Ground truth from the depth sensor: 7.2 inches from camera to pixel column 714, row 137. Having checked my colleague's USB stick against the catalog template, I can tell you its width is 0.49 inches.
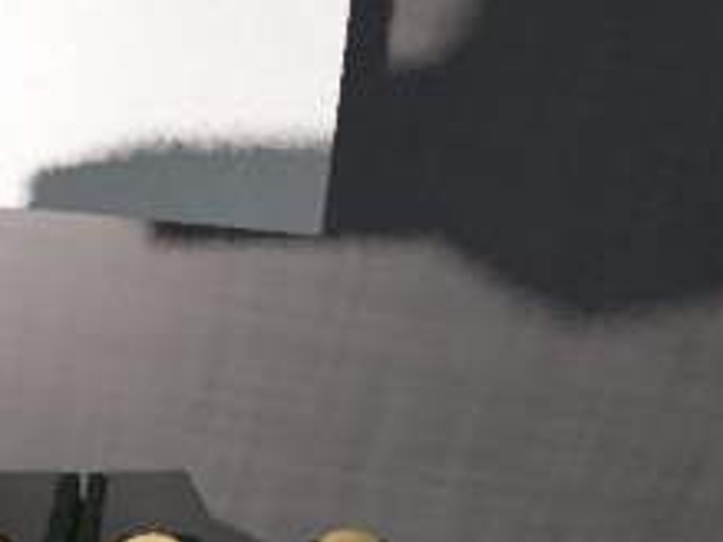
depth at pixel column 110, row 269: 6.8 inches
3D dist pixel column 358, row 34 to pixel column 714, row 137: 2.7 inches
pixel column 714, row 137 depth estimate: 7.2 inches
